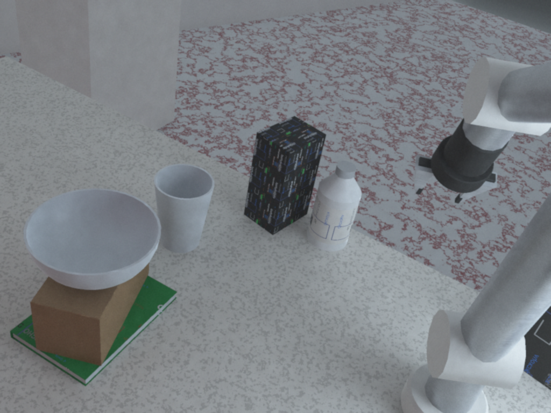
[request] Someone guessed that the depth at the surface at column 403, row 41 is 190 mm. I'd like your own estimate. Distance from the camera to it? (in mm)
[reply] 4061 mm
